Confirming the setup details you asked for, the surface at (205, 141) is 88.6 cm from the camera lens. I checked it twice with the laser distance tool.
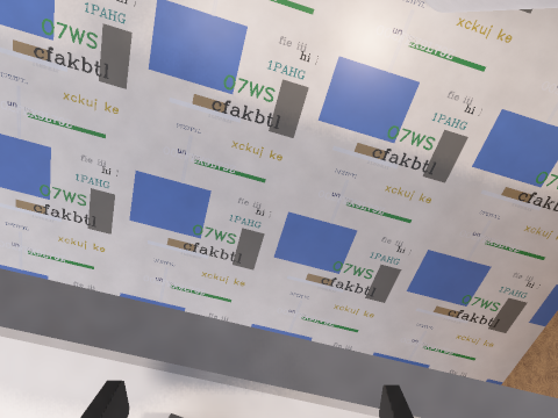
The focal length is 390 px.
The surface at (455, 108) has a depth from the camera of 82.5 cm.
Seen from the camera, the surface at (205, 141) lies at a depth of 88.6 cm.
